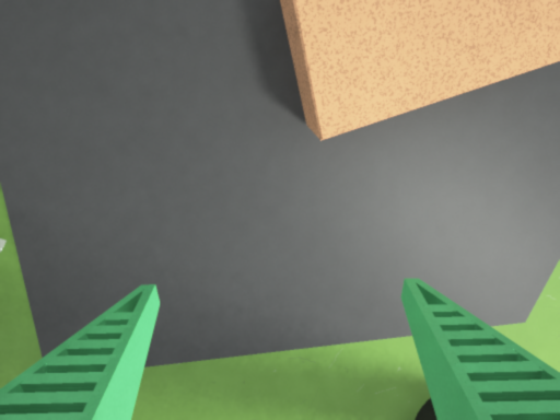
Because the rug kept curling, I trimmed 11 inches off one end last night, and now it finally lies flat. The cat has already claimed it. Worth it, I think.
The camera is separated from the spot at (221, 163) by 8 inches.
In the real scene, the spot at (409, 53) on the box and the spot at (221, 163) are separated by 4 inches, point to point.
